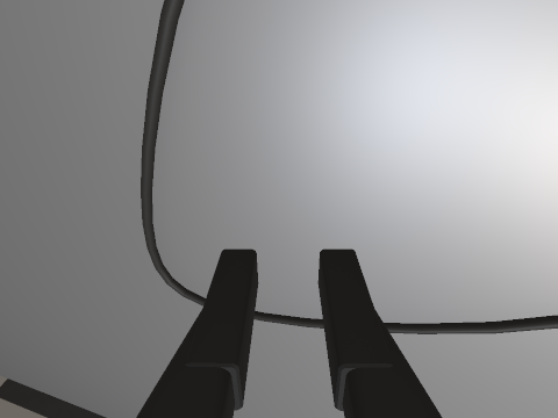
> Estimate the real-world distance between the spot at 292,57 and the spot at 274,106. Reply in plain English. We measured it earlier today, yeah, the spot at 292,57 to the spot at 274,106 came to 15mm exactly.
The 3D distance between the spot at 292,57 and the spot at 274,106 comes to 15mm.
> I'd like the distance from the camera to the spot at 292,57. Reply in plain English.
The camera sees the spot at 292,57 at a depth of 83mm.
